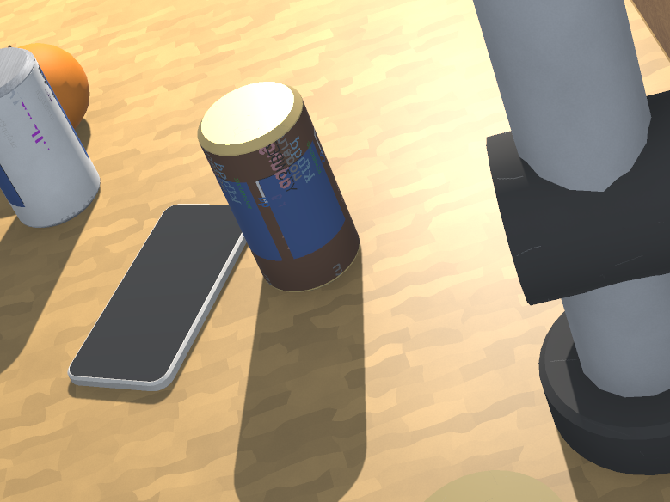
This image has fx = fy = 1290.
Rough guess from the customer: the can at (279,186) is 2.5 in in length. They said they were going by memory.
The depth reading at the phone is 32.5 in.
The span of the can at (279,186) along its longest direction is 5.2 in.
